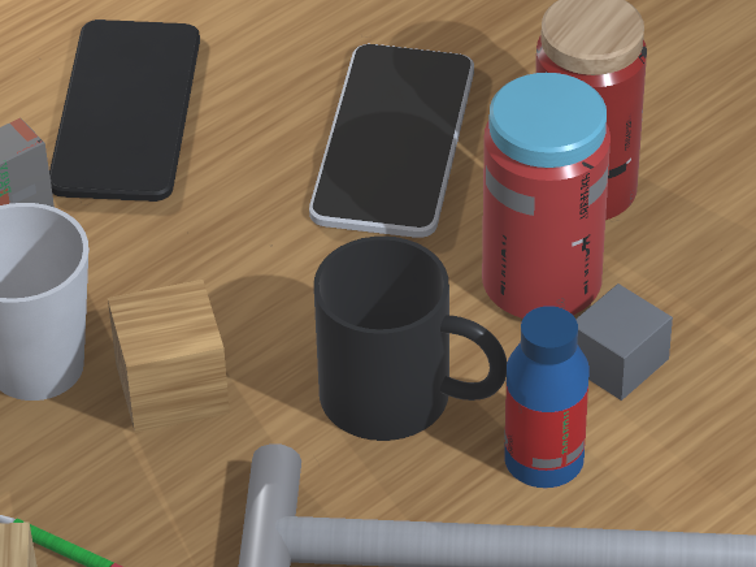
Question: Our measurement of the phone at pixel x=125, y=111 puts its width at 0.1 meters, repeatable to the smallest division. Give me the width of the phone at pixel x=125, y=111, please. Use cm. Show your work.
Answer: True span = 10.0 cm (as stated)
No estimate is needed, so the answer is 10.0 cm.
